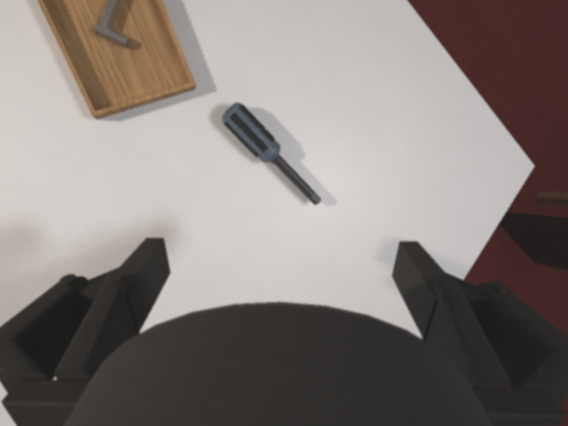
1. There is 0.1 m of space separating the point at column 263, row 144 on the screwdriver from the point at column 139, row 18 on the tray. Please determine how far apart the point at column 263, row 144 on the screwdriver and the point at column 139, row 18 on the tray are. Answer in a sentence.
The point at column 263, row 144 on the screwdriver and the point at column 139, row 18 on the tray are 0.1 m apart.
